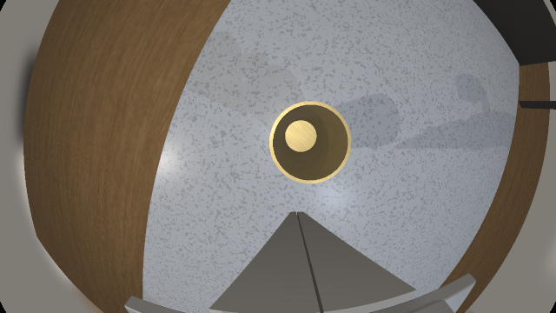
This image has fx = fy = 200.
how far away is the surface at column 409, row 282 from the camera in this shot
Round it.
~12 inches.
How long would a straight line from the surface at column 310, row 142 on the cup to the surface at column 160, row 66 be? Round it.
~55 inches.
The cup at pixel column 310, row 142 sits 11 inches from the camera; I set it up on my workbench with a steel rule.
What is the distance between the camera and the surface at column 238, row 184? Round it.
~12 inches.
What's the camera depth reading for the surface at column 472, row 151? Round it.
~11 inches.
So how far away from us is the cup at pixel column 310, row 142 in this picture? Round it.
11 inches.
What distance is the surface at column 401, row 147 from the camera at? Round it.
~11 inches.
